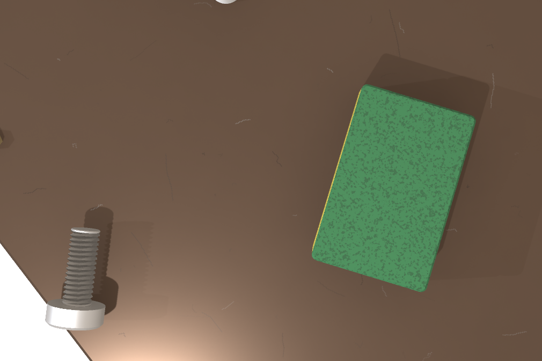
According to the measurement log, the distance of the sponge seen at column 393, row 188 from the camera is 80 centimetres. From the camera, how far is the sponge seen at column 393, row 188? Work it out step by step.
Depth = 80.0 cm (as stated)
Answer: 80.0 cm
